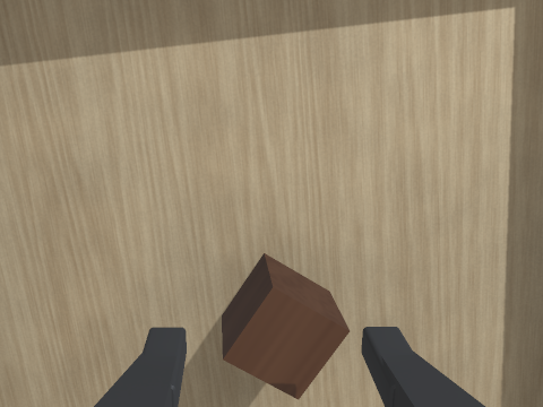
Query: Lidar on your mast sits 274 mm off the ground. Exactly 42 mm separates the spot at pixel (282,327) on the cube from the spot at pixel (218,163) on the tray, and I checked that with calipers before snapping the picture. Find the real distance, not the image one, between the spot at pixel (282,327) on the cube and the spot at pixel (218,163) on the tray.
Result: 42 mm.
